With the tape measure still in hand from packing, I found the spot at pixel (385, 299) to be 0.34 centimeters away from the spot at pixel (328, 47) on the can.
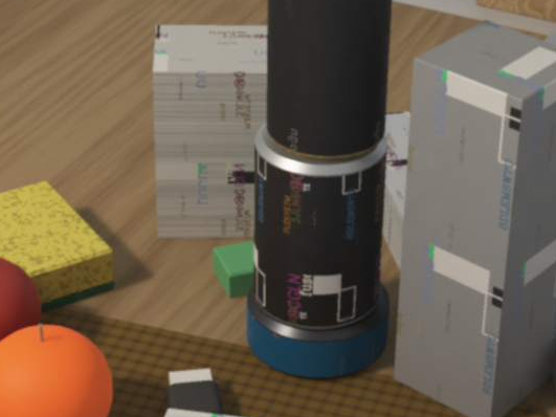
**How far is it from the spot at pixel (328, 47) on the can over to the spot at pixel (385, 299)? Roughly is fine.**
About 19 centimeters, going by the photo. Is 0.34 centimeters a typo?

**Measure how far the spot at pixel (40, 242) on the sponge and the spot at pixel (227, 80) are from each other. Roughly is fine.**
Approx. 15 centimeters

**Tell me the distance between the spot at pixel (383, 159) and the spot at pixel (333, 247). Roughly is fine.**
Approx. 6 centimeters

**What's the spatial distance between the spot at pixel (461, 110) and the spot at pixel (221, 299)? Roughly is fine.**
Approx. 25 centimeters

